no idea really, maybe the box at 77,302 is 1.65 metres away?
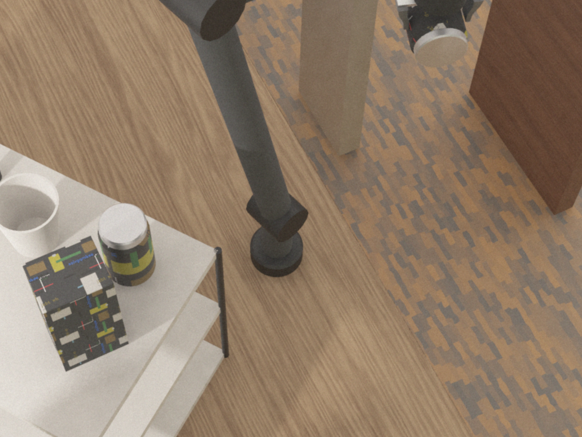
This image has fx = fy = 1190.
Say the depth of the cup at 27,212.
Approximately 1.49 metres.
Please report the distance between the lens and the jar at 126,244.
Approximately 1.37 metres.
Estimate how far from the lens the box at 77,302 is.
Approximately 1.28 metres.
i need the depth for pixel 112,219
Approximately 1.38 metres.
